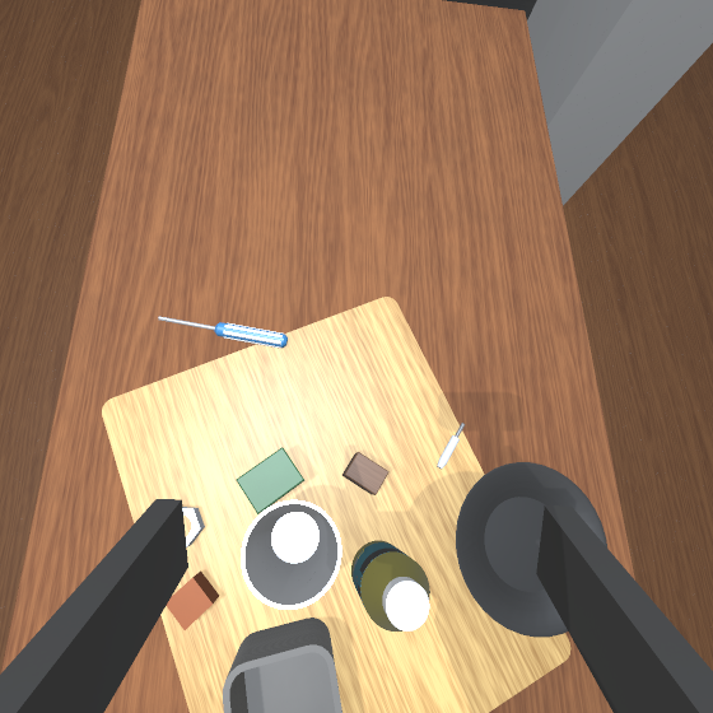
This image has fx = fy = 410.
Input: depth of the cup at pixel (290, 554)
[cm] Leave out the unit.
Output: 37.8
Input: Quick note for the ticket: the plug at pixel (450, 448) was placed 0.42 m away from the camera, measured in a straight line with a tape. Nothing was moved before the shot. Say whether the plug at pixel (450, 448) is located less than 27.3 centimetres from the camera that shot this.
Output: No
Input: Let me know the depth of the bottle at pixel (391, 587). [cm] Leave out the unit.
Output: 27.7
